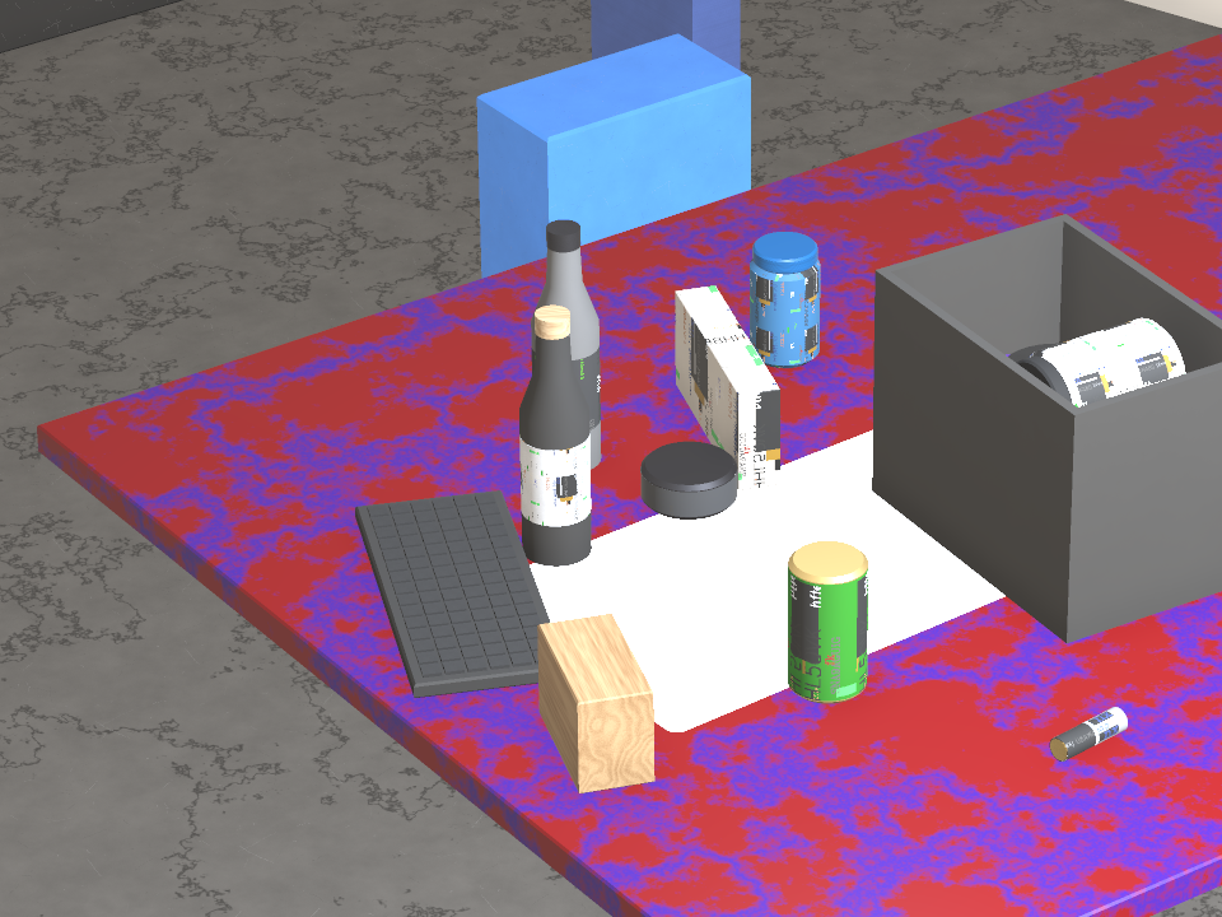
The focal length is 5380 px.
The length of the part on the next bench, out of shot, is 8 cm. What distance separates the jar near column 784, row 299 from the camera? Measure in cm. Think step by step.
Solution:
Physical span ≈ 12.4 cm
Endpoints: (784, 232), (784, 367)
Span in pixels = 367 - 232 = 135 px
Depth = focal length * physical span / span in pixels = 5380 * 12.4 / 135 = 494.2 cm
